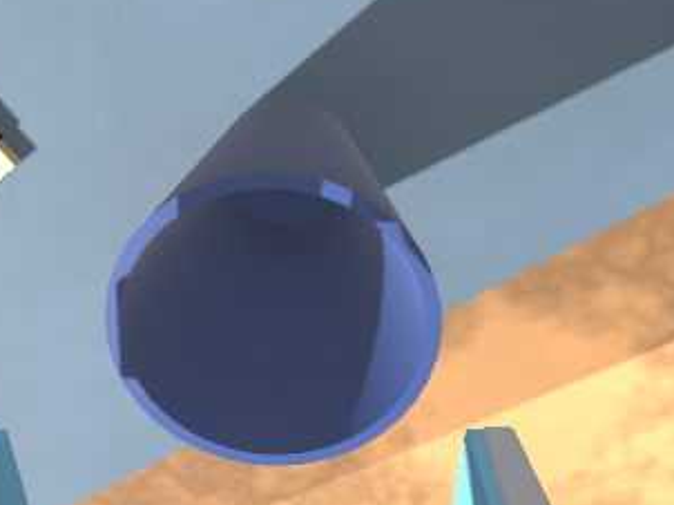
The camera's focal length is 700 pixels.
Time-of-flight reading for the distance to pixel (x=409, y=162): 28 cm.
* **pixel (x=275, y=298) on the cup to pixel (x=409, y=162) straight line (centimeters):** 8.4
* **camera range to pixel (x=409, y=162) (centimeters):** 28
